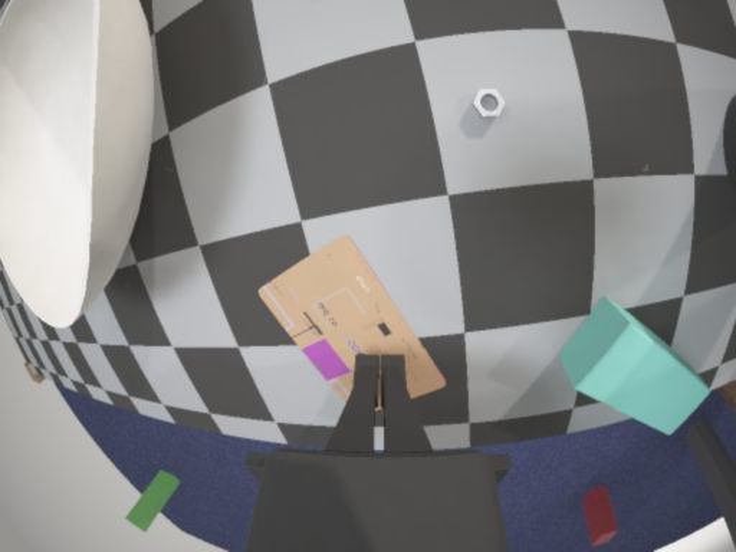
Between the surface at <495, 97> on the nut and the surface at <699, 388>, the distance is 170 millimeters.
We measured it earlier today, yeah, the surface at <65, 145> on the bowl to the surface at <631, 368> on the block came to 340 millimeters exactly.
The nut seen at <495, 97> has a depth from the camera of 91 millimeters.
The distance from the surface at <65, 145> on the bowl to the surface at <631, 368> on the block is 340 millimeters.
